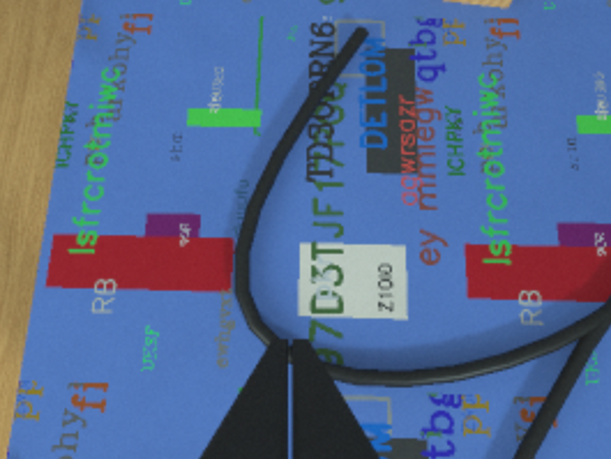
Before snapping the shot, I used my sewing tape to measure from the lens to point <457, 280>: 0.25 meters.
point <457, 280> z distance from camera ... 0.25 meters.
